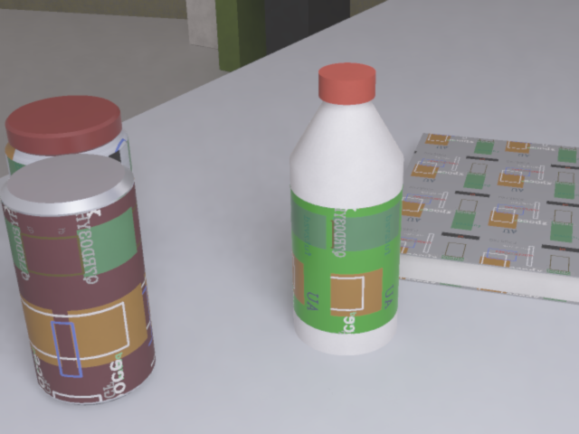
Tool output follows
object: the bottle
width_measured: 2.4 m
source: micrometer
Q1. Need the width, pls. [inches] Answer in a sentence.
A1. Roughly 2.4 inches. The 2.4 m figure must have the wrong number or unit.

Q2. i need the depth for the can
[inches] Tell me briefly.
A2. Roughly 16.6 inches.

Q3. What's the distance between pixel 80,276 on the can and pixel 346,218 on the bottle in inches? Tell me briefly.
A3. Looks like 5.5 inches.

